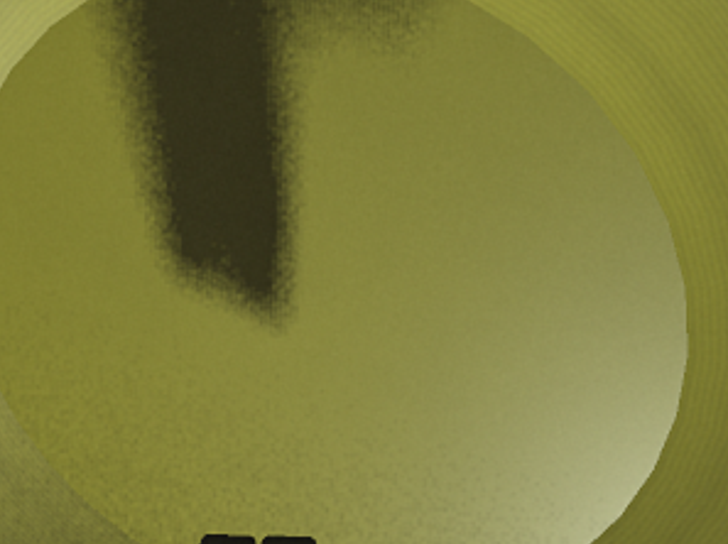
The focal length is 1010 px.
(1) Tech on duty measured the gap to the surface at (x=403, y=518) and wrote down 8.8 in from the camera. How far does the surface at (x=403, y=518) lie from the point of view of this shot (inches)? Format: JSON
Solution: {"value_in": 8.8}
